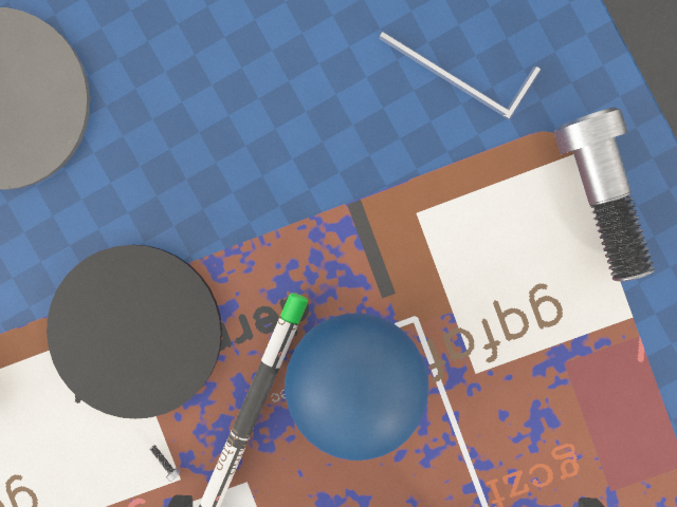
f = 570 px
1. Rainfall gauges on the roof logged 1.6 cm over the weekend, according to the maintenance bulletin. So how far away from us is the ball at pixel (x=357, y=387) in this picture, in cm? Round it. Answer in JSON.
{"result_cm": 23}
